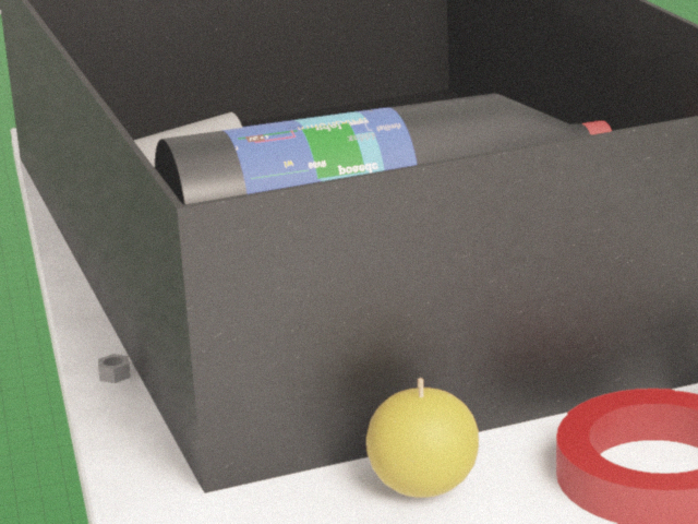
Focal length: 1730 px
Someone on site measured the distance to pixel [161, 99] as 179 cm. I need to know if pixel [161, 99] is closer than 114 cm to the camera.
no

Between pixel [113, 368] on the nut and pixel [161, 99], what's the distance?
about 56 cm

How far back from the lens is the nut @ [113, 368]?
about 129 cm

